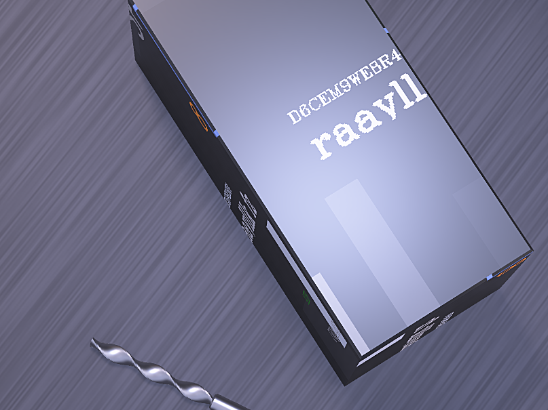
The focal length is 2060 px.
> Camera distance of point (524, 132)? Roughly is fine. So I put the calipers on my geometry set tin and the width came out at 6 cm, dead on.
68 cm
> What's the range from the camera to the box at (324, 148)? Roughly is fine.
60 cm
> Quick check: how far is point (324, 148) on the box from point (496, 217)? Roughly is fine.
5 cm
